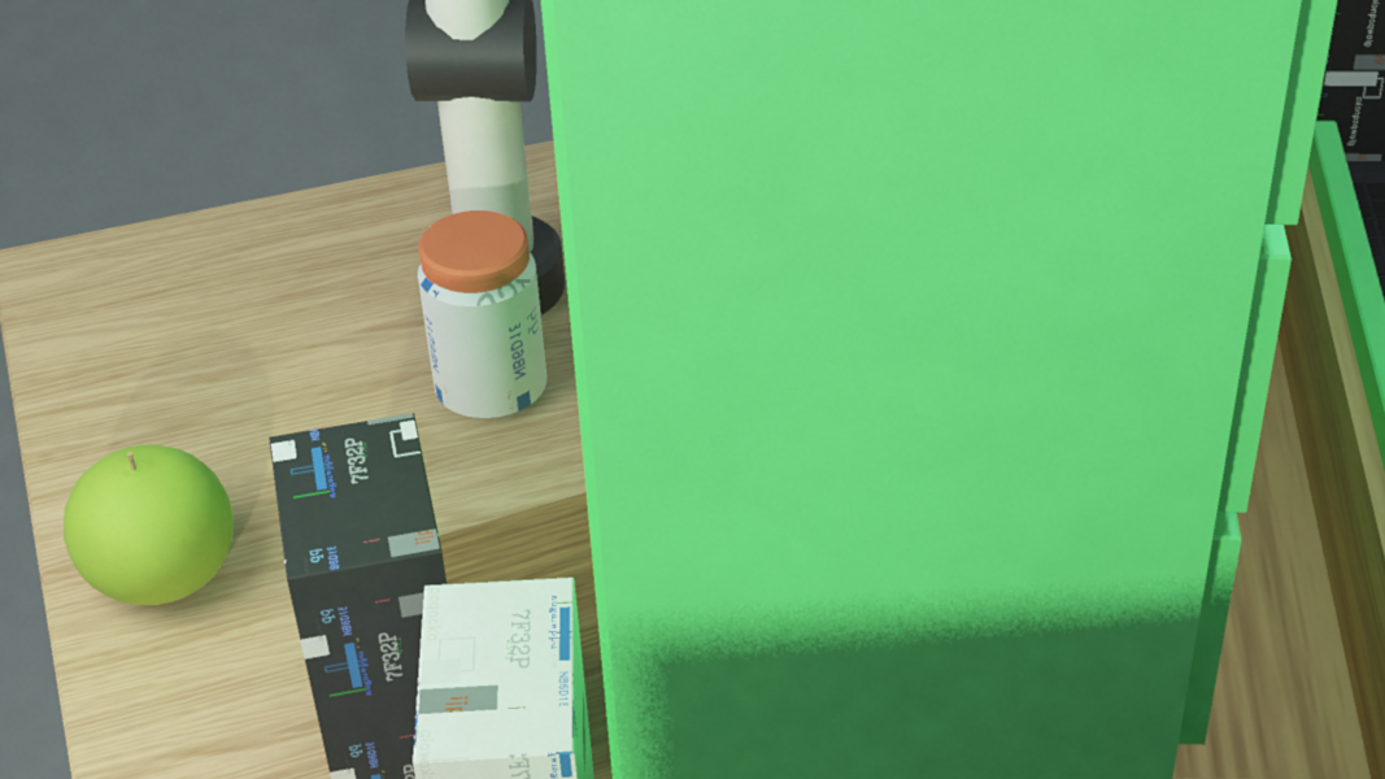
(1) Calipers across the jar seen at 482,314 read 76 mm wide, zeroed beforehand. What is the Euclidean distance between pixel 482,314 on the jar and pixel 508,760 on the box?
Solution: 500 mm.
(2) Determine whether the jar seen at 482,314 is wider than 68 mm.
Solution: Yes.
